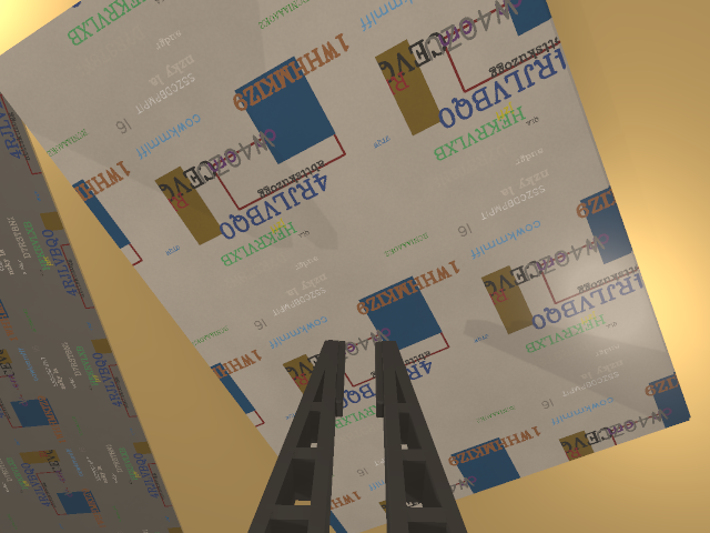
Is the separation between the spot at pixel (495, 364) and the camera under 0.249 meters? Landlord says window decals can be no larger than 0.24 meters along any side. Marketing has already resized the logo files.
yes
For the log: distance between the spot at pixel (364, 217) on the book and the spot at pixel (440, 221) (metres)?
about 0.026 meters
